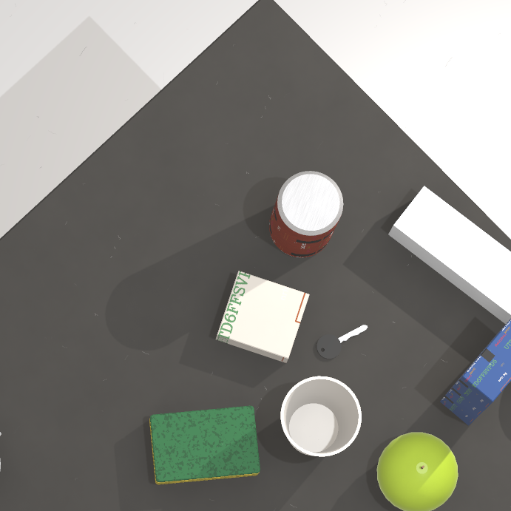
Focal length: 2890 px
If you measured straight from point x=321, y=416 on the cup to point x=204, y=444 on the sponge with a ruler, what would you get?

It's about 0.13 meters.

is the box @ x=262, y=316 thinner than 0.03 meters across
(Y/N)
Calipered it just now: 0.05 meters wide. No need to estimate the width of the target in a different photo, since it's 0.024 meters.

N

